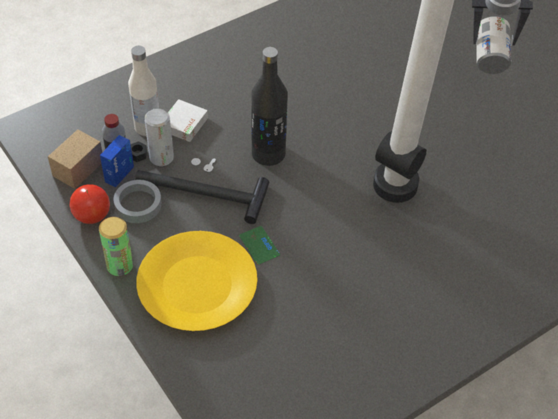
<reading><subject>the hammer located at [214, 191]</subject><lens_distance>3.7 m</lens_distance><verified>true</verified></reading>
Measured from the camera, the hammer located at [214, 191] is 3.7 m away.
